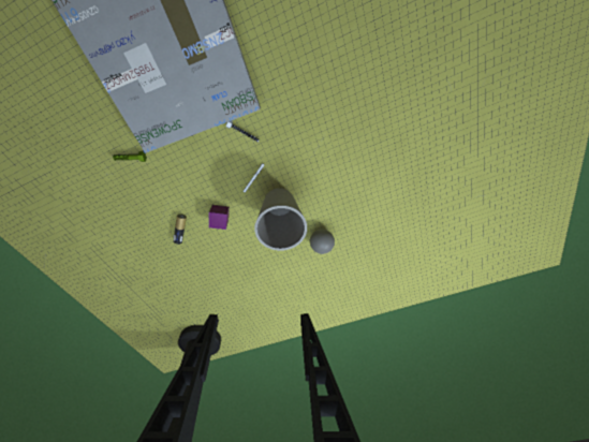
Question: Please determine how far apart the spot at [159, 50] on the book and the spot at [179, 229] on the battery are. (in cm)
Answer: 22.8

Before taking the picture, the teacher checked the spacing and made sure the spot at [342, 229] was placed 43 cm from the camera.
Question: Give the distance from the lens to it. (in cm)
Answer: 43

